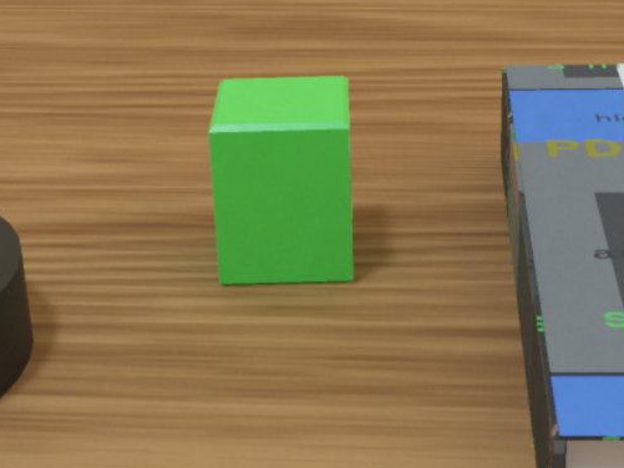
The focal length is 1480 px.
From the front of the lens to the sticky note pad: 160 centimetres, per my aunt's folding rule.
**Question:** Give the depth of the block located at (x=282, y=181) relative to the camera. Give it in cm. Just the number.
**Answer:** 37

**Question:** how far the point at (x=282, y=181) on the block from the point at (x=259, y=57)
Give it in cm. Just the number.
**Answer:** 20

